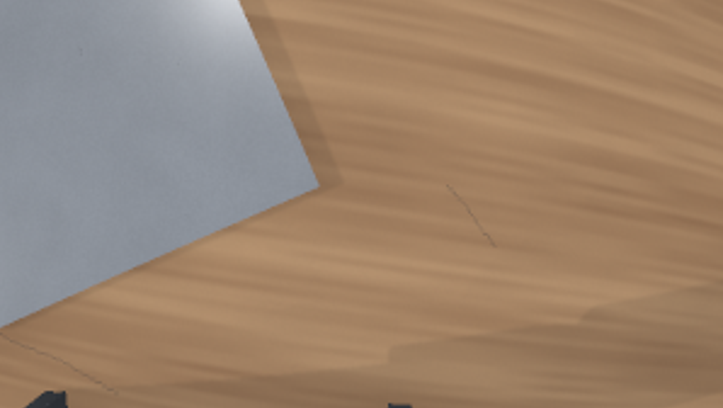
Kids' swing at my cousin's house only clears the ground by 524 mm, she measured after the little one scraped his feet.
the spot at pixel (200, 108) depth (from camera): 128 mm
